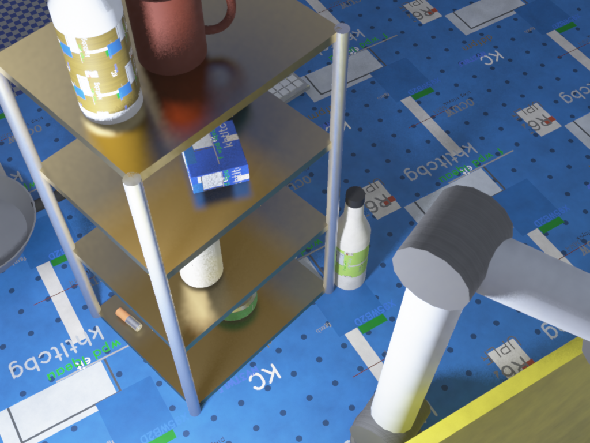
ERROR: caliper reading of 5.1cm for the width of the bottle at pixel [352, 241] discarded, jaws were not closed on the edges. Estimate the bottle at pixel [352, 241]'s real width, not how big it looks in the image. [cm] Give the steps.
Distance ≈ 126.9 cm
Opposite edges: (337, 237), (369, 239)
Size in the image = √((369 − 337)² + (239 − 237)²) = 32 px
Focal length ≈ 800 px
True size = distance × size in the image / focal length = 126.9 × 32 / 800 = 5.1 cm
